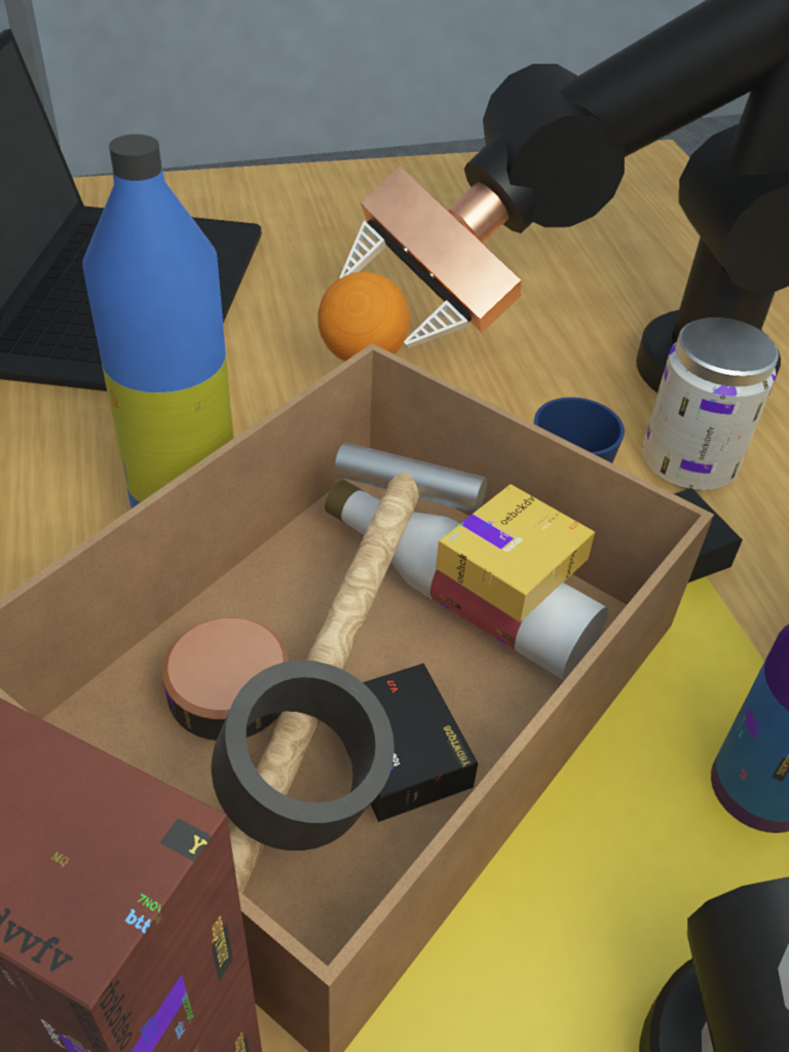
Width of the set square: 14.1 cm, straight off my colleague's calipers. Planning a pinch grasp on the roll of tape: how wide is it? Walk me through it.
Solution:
Distance ≈ 56.0 cm
Opposite edges: (224, 723), (380, 790)
Size in the image = √((380 − 224)² + (790 − 723)²) = 170 px
Focal length ≈ 1000 px
True size = distance × size in the image / focal length = 56.0 × 170 / 1000 = 9.5 cm
